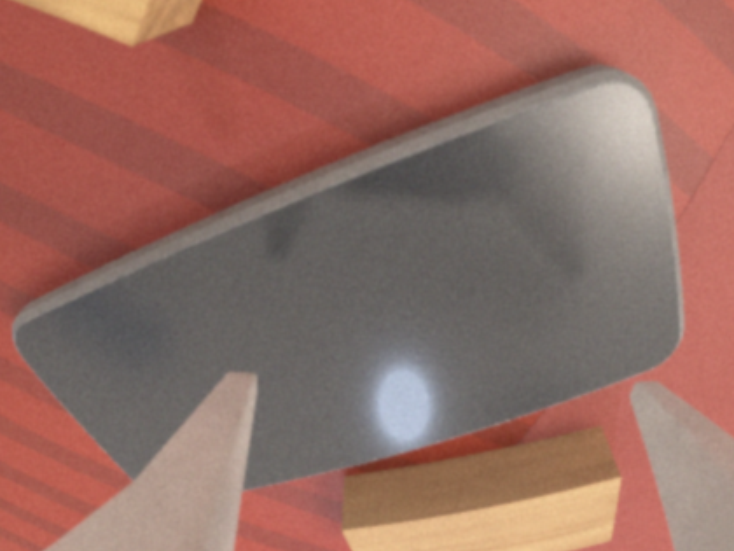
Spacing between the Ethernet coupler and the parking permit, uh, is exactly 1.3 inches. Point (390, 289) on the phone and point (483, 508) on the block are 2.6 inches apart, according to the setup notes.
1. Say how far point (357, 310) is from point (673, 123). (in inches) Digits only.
3
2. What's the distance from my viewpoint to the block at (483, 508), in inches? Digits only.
5.3
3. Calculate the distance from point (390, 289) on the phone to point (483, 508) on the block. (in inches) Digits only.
2.6
